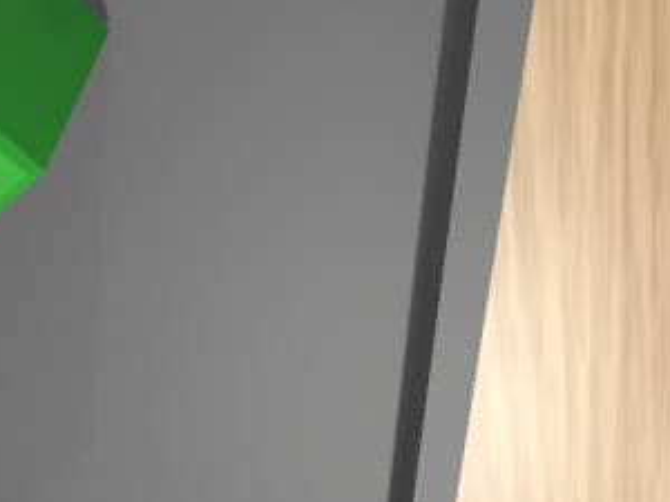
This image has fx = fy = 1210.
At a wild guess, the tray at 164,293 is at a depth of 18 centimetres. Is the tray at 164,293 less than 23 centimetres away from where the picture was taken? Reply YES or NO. YES
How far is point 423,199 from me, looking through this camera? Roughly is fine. 16 centimetres
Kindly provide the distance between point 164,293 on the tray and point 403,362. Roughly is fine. 4 centimetres
